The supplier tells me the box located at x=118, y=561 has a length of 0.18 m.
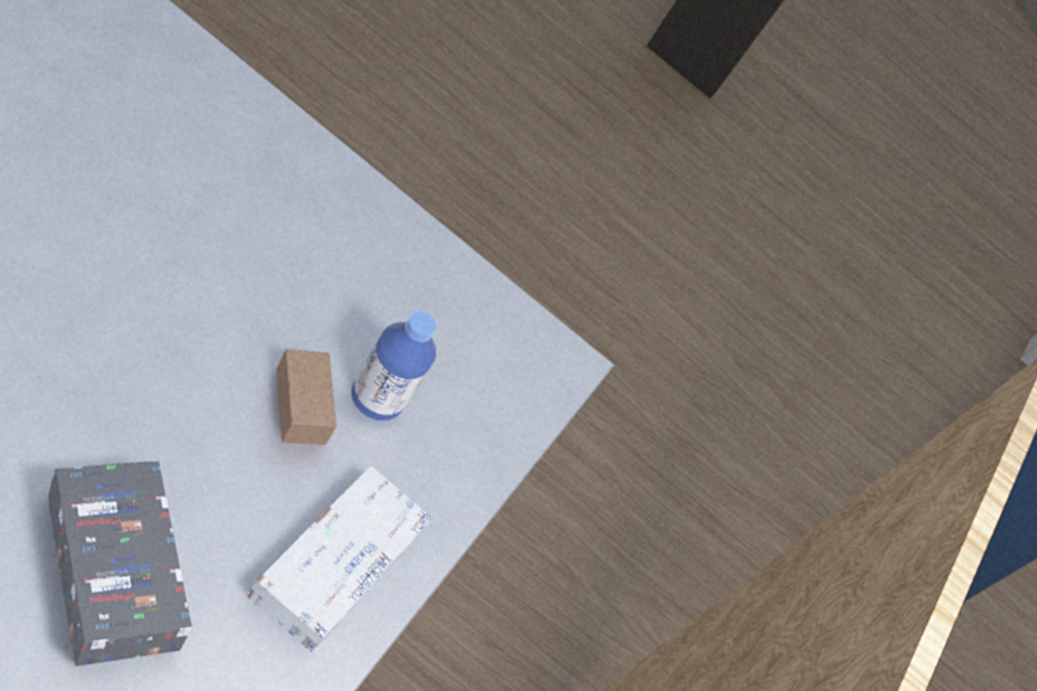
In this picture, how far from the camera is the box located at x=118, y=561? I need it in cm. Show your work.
True size: about 18.0 cm, as given
Edge pixels: (104, 465), (135, 656)
Size in the image = sqrt((135 - 104)^2 + (656 - 465)^2) = 193 px
Focal length: about 1350 px
Distance from the camera = focal length * true size / size in the image = 1350 * 18.0 / 193 = 125.9 cm
